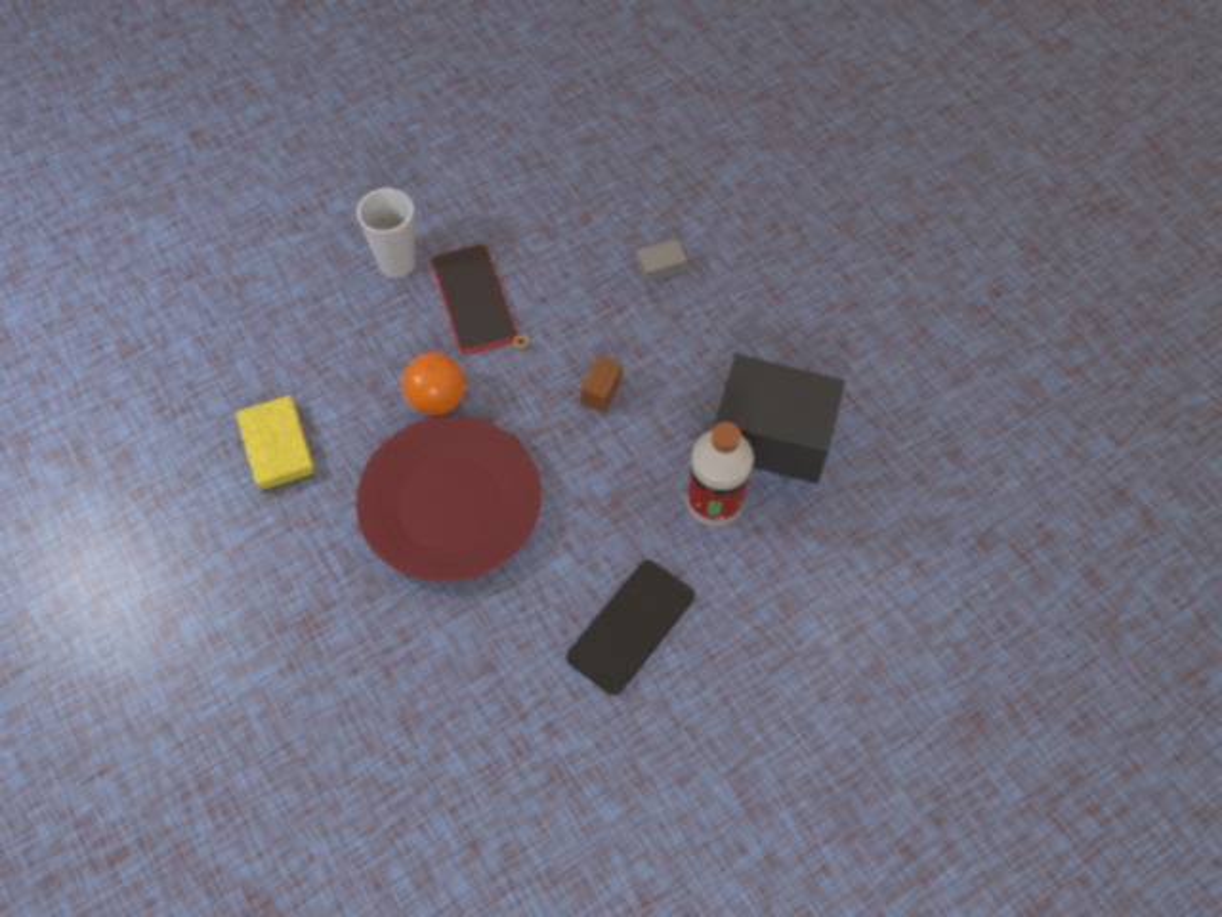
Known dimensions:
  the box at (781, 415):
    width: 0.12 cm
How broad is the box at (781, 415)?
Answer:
About 0.12 meters, going by the photo. Is 0.12 cm a typo?
